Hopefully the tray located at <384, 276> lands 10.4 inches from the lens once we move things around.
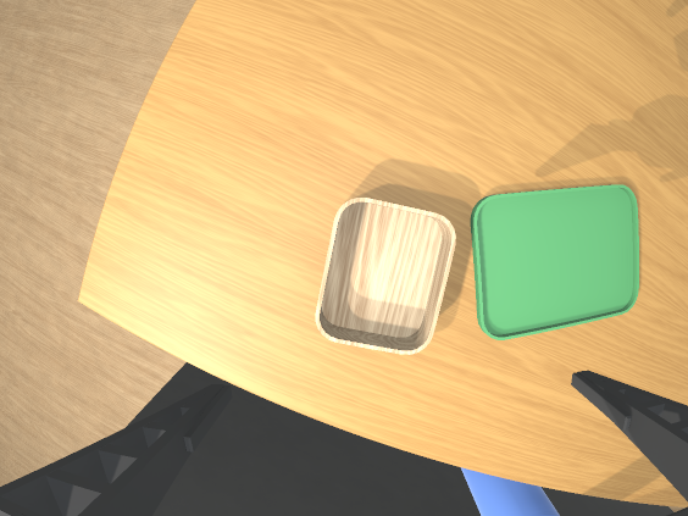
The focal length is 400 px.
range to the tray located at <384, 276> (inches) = 13.1
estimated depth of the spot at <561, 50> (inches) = 12.1
